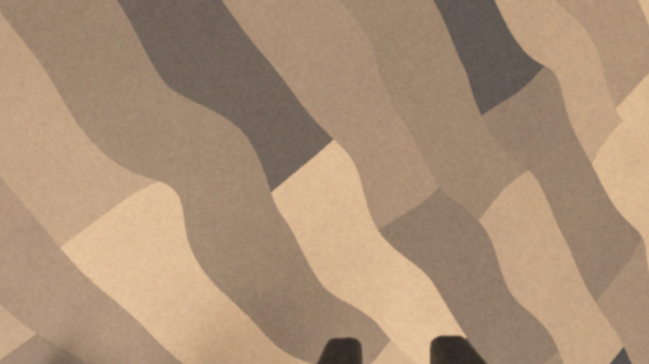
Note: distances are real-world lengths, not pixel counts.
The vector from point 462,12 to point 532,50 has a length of 0.051 m.
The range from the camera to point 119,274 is 0.275 m.
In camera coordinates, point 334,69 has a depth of 0.304 m.
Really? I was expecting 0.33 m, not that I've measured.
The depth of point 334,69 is 0.304 m.
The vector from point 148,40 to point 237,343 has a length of 0.148 m.
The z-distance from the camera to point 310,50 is 0.299 m.
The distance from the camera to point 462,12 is 0.328 m.
